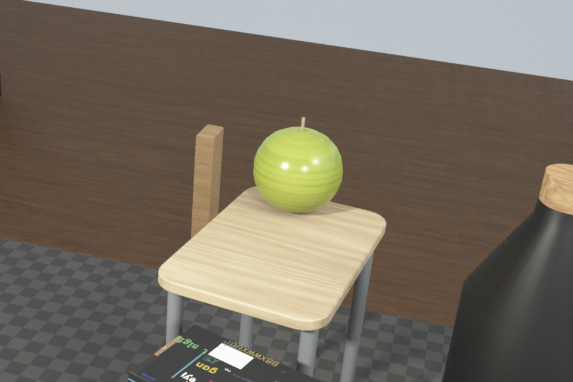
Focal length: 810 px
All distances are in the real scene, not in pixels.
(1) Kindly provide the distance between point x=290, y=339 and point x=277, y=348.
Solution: roughly 22 millimeters
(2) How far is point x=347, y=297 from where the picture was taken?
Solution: roughly 2169 millimeters
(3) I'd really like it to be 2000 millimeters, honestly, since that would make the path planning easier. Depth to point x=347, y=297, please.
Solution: roughly 2169 millimeters
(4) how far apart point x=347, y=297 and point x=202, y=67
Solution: roughly 2142 millimeters
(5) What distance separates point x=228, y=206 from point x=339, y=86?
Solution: roughly 3410 millimeters
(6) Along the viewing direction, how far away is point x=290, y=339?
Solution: roughly 799 millimeters
